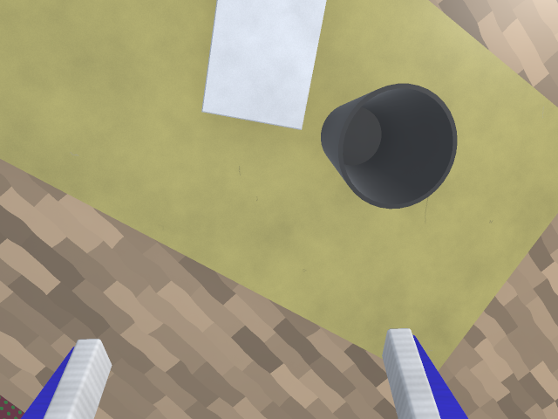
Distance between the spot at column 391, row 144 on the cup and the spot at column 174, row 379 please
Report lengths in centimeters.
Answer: 29.6 cm.
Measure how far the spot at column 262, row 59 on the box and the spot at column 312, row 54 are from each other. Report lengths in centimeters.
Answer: 3.9 cm.
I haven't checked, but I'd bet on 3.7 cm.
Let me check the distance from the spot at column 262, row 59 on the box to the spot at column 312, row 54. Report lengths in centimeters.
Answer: 3.9 cm.
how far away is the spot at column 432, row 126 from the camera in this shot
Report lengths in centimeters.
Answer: 28.6 cm.
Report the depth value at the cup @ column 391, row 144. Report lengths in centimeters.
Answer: 34.2 cm.
